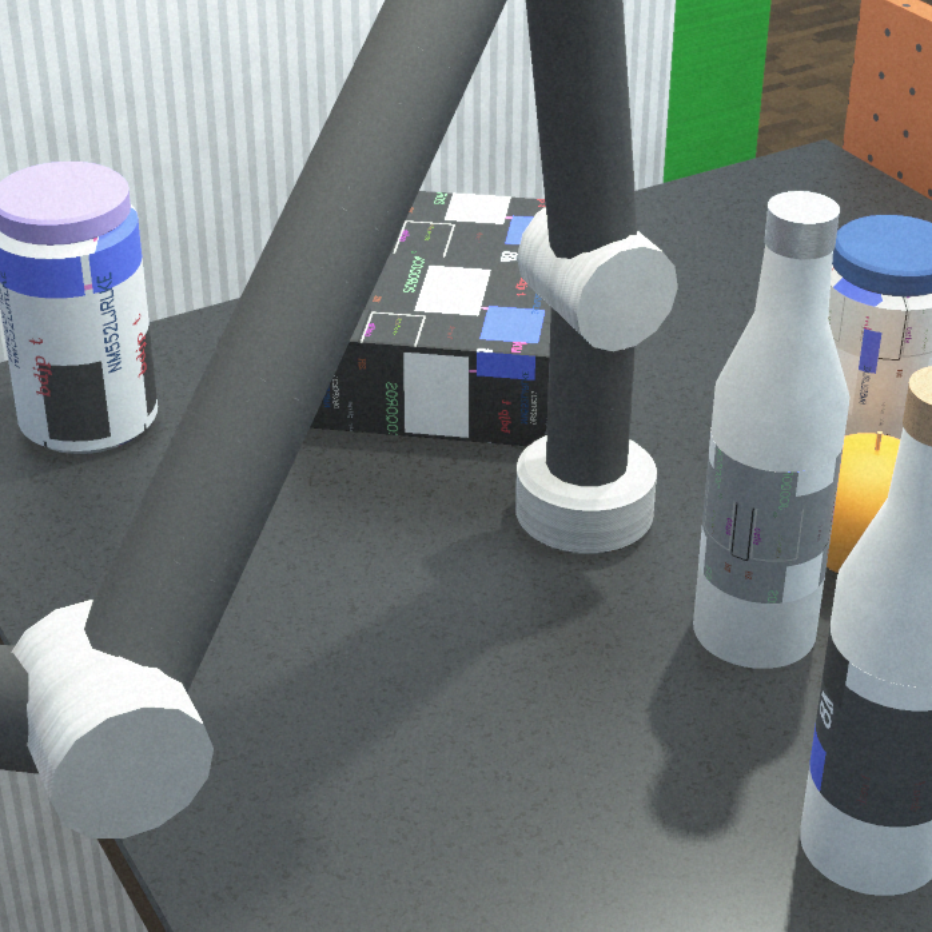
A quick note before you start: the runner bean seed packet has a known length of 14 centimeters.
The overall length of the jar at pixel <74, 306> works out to 15.9 centimeters.
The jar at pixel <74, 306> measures 7.8 centimeters across.
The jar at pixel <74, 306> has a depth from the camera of 97.5 centimeters.
